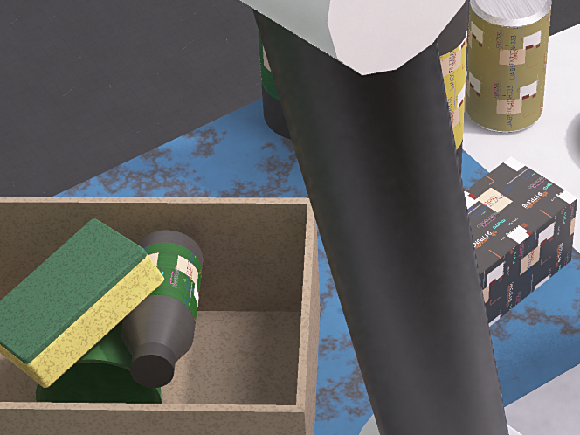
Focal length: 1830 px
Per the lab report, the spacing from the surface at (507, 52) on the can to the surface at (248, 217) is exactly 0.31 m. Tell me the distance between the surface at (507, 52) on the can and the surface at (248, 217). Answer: 0.31 m.
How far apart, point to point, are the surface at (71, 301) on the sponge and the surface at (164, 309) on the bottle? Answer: 0.07 m.
